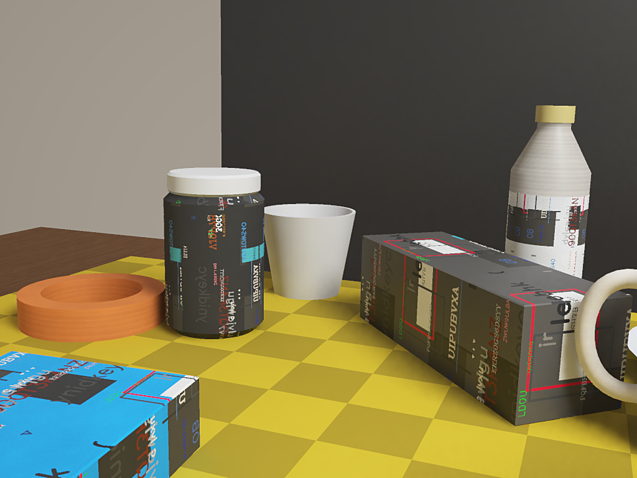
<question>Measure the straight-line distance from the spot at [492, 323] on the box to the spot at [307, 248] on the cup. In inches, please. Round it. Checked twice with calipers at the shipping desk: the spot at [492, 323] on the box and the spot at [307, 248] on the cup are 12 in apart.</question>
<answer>12 in</answer>
